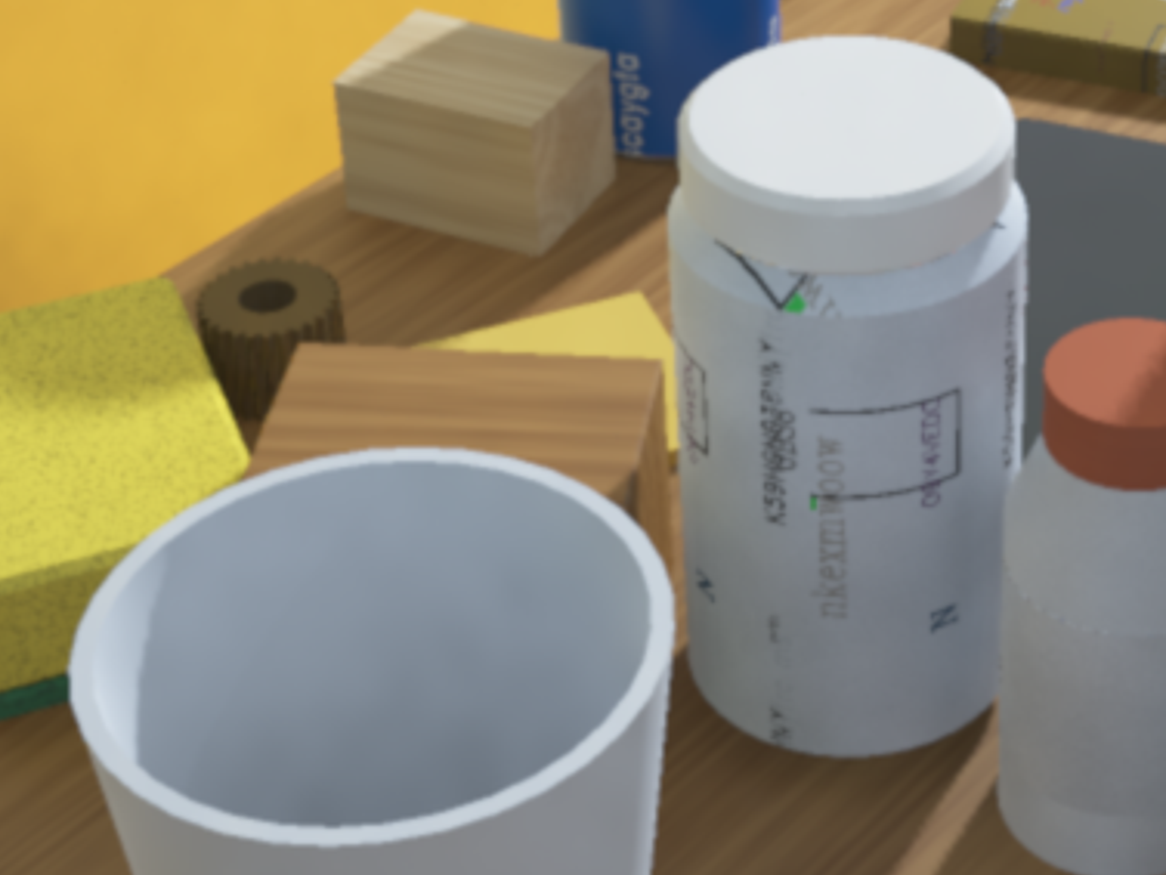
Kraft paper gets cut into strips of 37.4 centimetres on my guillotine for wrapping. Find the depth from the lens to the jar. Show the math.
Real size ≈ 12.8 cm
Edge pixels: (847, 38), (847, 755)
Size in pixels = 755 − 38 = 717 px
Focal length ≈ 3010 px
Depth = focal length × real size / size in pixels = 3010 × 12.8 / 717 = 53.7 cm
